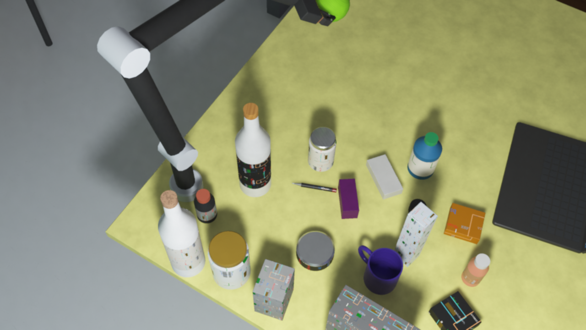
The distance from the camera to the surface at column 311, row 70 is 173.4 centimetres.
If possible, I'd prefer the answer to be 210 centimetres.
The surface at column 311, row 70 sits 173.4 centimetres from the camera.
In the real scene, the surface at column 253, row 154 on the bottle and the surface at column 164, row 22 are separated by 37 centimetres, point to point.
